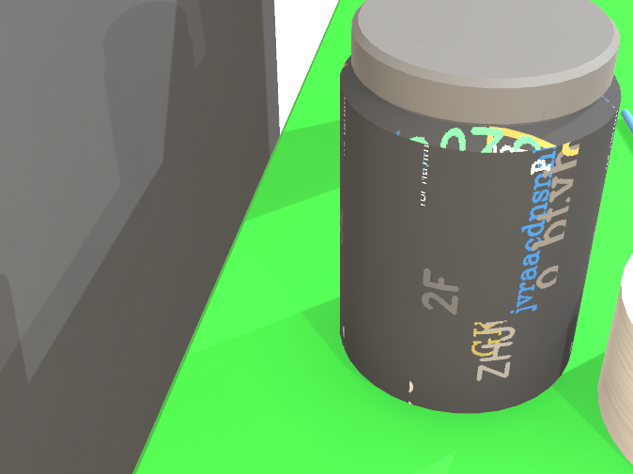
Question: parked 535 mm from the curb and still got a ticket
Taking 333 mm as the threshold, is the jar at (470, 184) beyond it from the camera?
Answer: No

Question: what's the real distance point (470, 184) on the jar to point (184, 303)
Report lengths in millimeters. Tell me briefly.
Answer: I'd say 524 mm.

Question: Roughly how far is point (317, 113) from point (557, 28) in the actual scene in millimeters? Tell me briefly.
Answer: Roughly 235 mm in a straight line.

